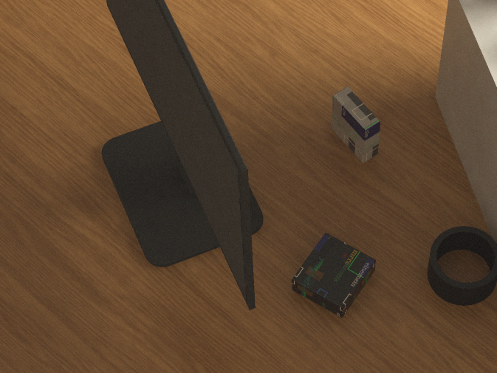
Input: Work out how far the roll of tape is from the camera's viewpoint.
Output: 203 centimeters
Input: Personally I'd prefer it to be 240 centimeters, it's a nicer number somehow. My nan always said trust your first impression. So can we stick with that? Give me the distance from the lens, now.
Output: 203 centimeters
